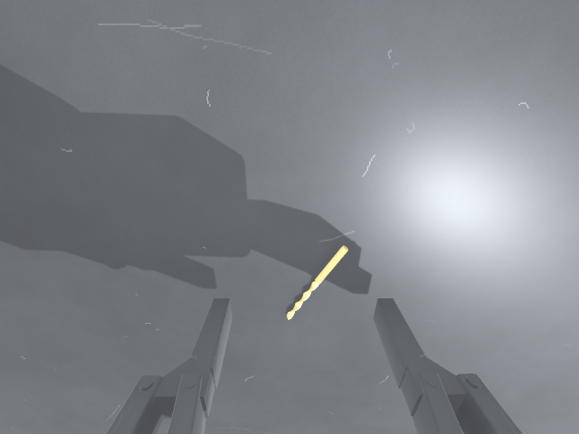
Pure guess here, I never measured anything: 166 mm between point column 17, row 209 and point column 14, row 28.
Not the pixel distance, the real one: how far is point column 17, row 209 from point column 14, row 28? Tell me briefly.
Around 79 mm.
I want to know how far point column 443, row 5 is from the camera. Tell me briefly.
Close to 86 mm.
